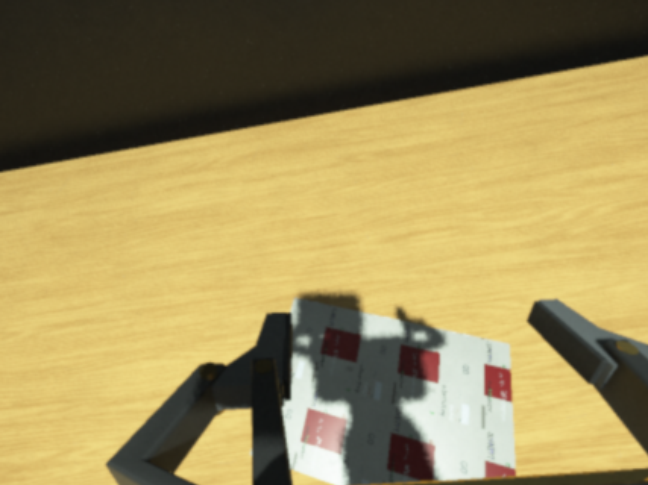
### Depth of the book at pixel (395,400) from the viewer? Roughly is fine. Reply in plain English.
The book at pixel (395,400) sits about 31 centimetres away.

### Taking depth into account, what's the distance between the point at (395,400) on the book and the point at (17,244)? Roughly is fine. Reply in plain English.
My estimate is 62 centimetres.

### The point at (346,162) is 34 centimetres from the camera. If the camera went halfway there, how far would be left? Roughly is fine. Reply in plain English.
Going by the figure you gave, it's 17 centimetres.

